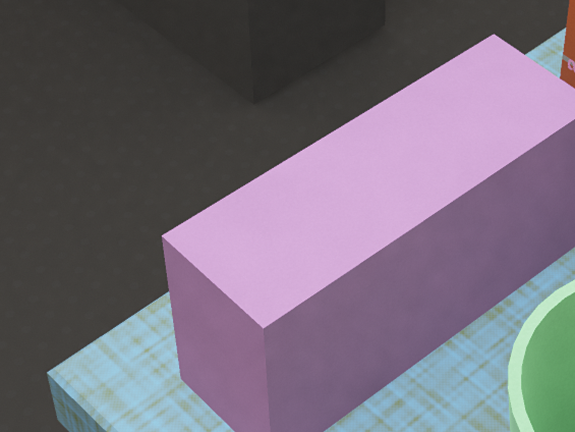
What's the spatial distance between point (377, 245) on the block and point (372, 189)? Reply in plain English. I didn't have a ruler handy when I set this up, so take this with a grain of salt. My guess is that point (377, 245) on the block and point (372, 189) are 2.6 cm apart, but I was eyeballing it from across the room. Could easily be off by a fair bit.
The distance from point (377, 245) on the block to point (372, 189) is 2.3 cm.

